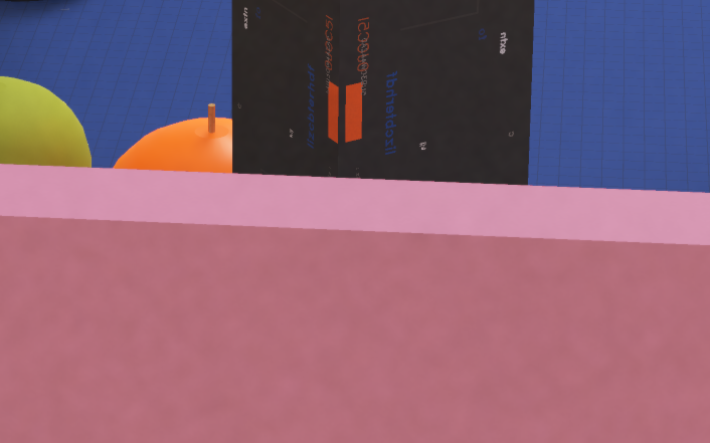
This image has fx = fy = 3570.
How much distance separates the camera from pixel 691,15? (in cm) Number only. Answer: 157.2
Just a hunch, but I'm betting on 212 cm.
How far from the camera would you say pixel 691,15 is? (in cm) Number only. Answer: 157.2
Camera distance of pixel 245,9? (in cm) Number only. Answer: 113.9
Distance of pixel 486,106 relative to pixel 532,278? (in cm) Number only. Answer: 55.8
